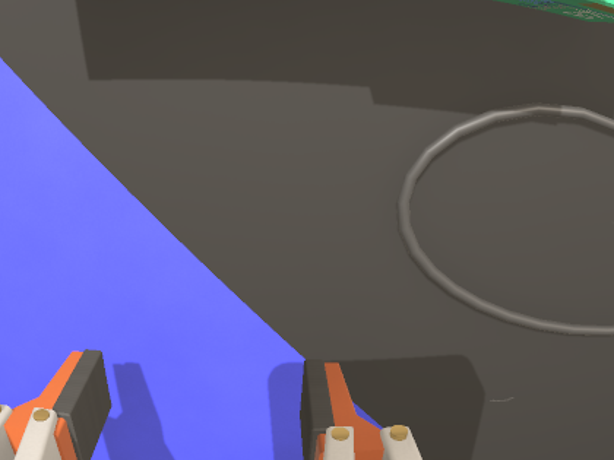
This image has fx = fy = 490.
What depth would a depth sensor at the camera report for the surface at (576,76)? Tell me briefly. Roughly 0.139 m from the viewpoint.
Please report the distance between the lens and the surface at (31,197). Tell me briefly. 0.145 m, roughly.
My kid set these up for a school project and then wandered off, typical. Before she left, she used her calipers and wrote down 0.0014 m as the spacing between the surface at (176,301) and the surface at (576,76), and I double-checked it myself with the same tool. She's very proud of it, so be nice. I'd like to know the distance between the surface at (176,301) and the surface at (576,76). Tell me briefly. I think there's been a mix-up: it looks like 0.155 m, not 0.0014 m.
